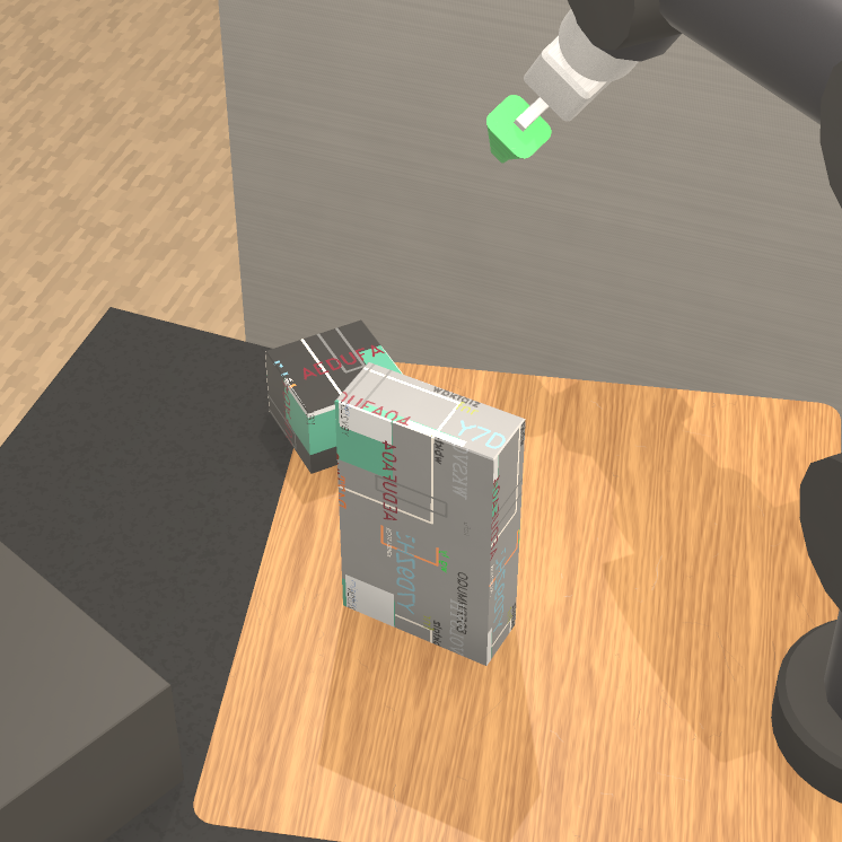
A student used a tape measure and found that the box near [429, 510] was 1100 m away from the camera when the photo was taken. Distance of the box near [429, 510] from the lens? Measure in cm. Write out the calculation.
1100 m can't be right, so I'll go by the picture.
True size ~ 10.3 cm
Edge pixels: (340, 509), (519, 518)
Size in pixels = sqrt((519 - 340)**2 + (518 - 509)**2) = 179 px
Focal length ~ 1940 px
Depth = focal length * true size / size in pixels = 1940 * 10.3 / 179 = 111.6 cm
